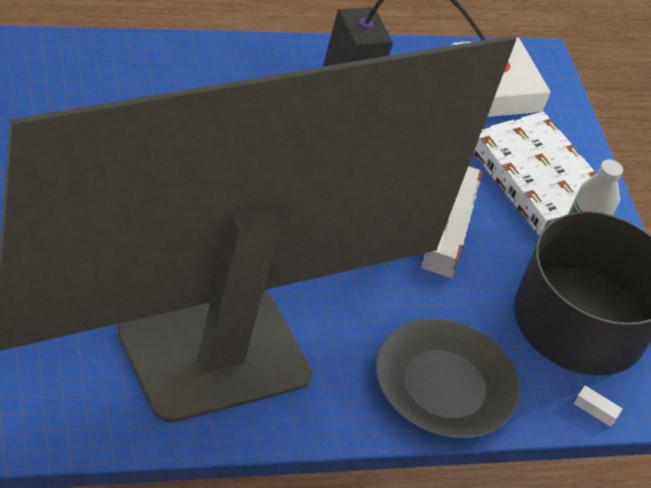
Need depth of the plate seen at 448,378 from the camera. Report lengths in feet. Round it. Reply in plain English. 7 feet, roughly.
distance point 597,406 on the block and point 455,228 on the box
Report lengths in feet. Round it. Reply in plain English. Looks like 1 foot.
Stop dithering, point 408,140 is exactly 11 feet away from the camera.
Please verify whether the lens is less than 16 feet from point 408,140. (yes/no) yes
